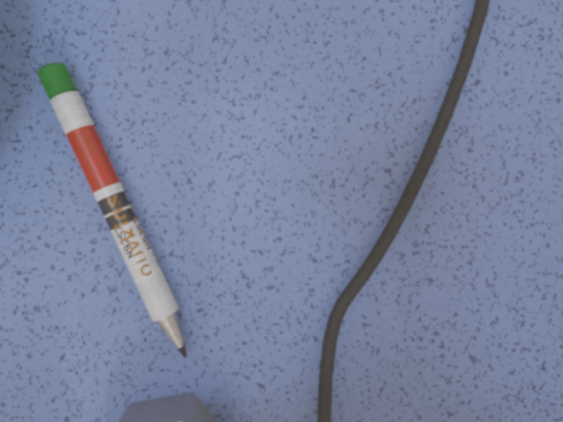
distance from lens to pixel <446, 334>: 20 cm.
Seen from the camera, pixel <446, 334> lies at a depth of 20 cm.
